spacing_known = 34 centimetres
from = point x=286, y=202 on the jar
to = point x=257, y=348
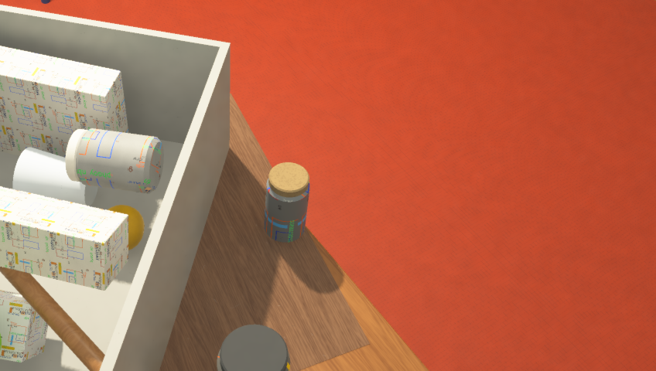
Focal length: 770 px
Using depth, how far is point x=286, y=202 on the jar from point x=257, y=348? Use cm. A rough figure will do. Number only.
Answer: 34
